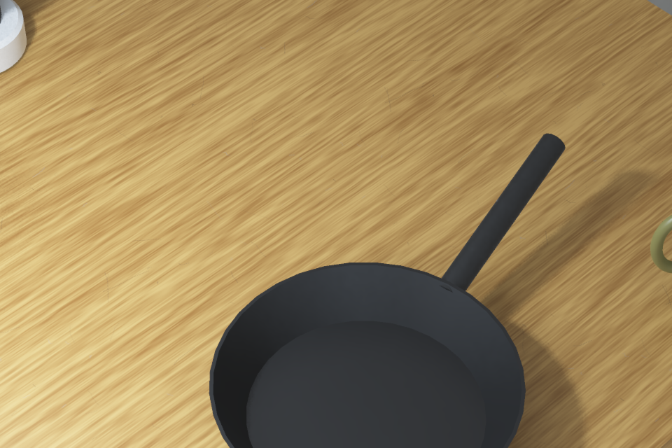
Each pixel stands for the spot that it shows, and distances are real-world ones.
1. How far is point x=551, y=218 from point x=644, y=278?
0.1 metres
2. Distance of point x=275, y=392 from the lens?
1.45 metres
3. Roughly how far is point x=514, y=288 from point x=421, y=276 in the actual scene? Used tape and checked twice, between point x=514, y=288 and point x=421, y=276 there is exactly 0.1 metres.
0.1 metres
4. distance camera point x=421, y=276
1.58 metres
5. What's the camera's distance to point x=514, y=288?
1.64 metres
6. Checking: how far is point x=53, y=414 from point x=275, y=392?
0.18 metres
